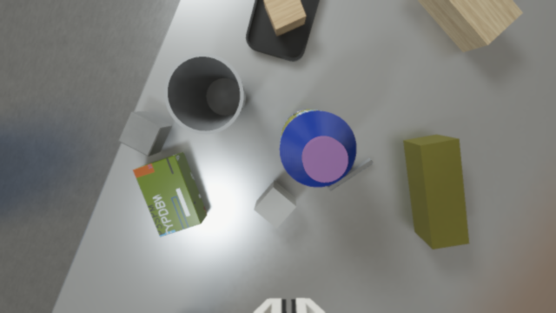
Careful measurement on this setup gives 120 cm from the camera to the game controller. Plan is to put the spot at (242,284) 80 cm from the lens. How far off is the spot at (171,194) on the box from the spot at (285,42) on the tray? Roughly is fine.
21 cm
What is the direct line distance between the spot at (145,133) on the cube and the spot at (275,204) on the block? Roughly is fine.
16 cm
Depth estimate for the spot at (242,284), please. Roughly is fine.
40 cm
